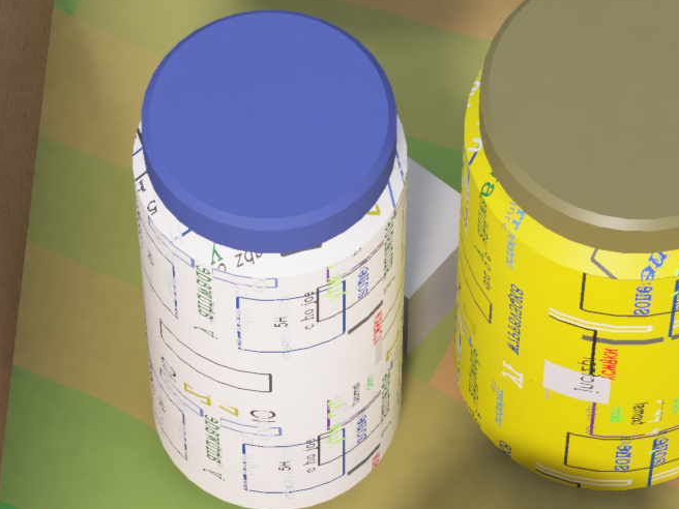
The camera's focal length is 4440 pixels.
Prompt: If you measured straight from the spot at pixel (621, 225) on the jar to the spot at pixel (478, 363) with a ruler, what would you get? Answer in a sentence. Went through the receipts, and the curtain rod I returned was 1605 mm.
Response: Measured point to point, the spot at pixel (621, 225) on the jar and the spot at pixel (478, 363) are 107 mm apart.

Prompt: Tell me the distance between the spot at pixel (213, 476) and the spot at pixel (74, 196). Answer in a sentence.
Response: Between the spot at pixel (213, 476) and the spot at pixel (74, 196), the distance is 102 mm.

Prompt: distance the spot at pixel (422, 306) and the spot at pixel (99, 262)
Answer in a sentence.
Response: The vector from the spot at pixel (422, 306) to the spot at pixel (99, 262) has a length of 91 mm.

